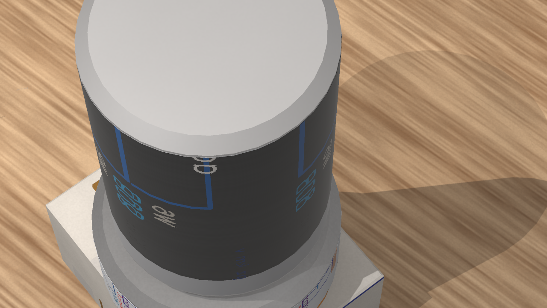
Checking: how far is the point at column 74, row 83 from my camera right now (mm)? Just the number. 640
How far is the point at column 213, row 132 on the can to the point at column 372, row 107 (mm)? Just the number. 236
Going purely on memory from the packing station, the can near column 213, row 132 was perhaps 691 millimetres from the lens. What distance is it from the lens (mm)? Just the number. 406
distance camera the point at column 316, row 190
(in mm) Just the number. 467
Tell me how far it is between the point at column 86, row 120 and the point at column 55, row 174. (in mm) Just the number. 27
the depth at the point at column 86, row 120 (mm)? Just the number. 632
